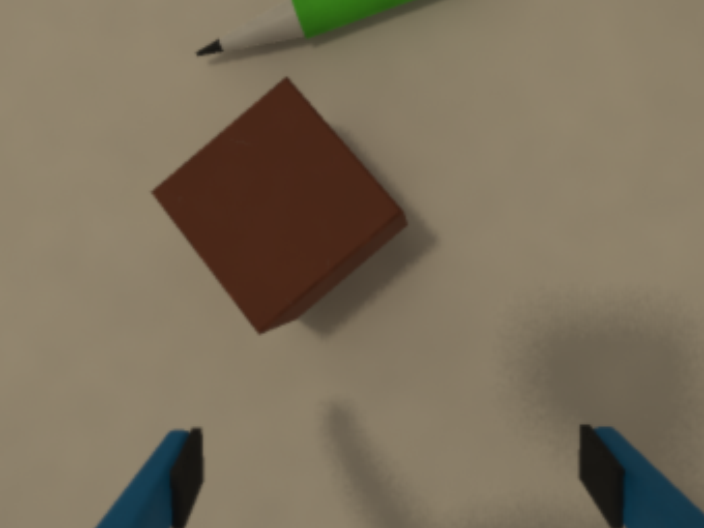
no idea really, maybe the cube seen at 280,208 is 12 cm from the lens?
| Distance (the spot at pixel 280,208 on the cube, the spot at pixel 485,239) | 7.4 cm |
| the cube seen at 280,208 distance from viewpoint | 15.2 cm |
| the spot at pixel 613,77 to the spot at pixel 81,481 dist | 22.1 cm |
